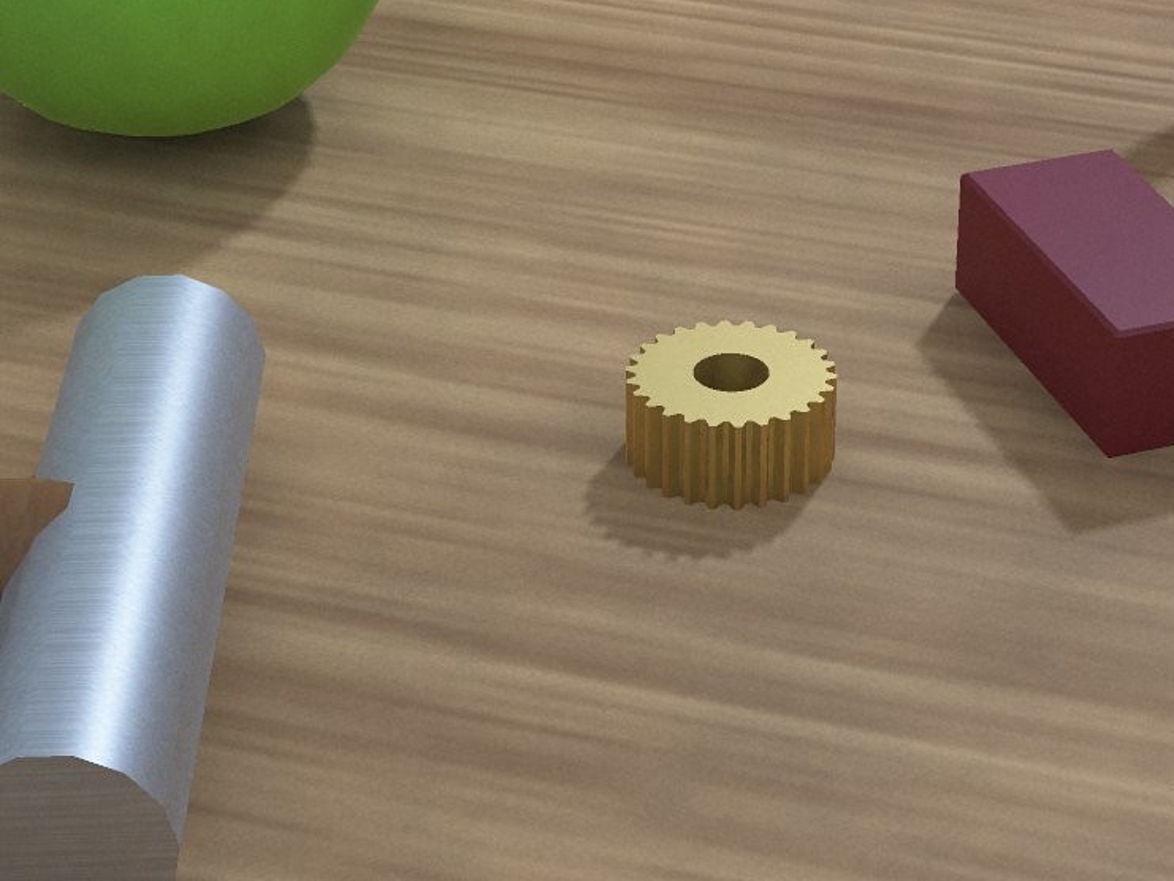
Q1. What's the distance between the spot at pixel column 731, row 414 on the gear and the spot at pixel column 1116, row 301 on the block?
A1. roughly 5.8 centimeters

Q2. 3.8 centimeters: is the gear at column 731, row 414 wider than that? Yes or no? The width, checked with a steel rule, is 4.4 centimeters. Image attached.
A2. yes

